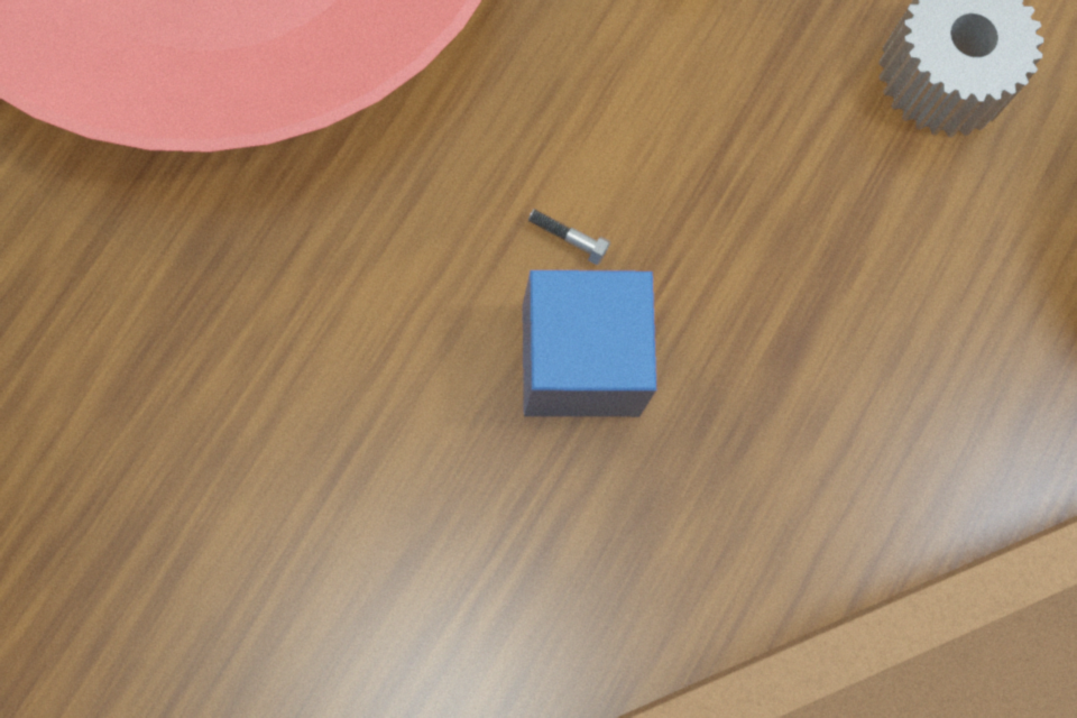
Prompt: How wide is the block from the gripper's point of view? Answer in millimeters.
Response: 30

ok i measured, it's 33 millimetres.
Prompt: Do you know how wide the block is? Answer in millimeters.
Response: 33

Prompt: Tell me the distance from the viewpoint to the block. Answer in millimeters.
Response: 395

